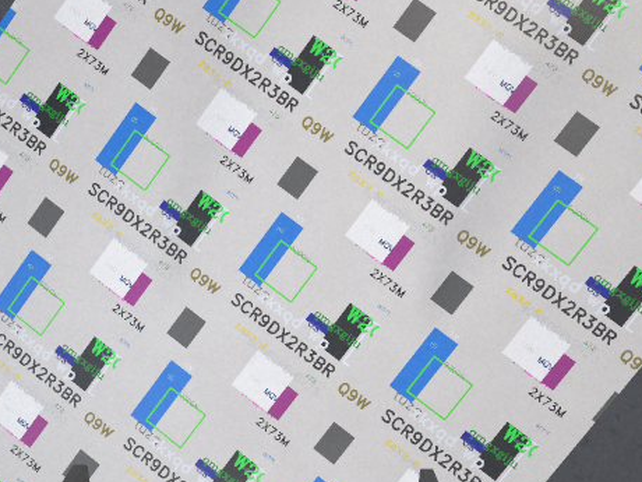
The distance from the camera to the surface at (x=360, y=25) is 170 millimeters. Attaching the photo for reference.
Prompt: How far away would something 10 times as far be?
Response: 1700 millimeters.

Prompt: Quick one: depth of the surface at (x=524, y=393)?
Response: 163 millimeters.

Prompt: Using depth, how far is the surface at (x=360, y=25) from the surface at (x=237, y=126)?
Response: 50 millimeters.

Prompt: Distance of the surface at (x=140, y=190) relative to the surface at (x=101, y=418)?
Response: 78 millimeters.

